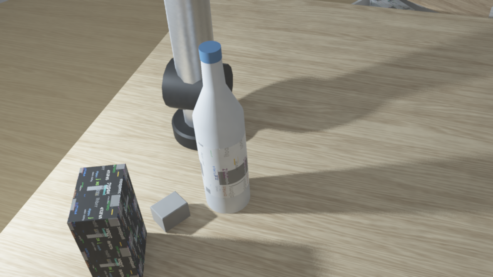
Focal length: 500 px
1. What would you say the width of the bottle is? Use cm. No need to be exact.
approx. 7 centimetres
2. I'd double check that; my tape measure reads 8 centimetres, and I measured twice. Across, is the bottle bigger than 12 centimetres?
no
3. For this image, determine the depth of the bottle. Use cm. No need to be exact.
approx. 80 centimetres
